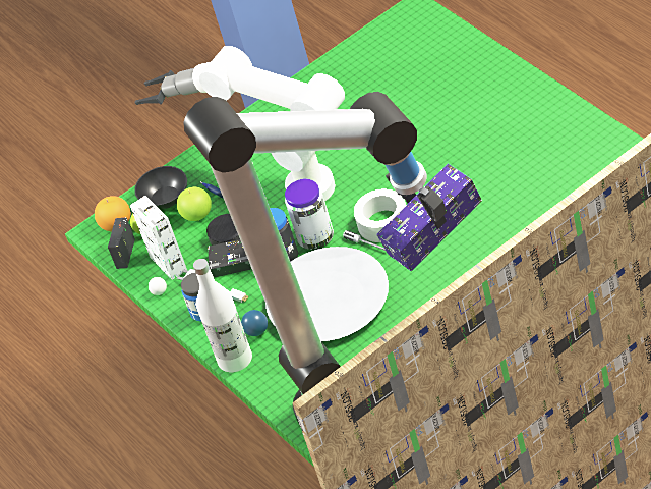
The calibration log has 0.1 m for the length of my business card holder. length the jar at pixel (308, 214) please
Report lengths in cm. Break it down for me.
Distance ≈ 484.1 cm
Opposite edges: (298, 181), (319, 247)
Size in pixels = sqrt((319 - 298)^2 + (247 - 181)^2) = 69 px
Focal length ≈ 2220 px
Actual size = distance * size in pixels / focal length = 484.1 * 69 / 2220 = 15.0 cm
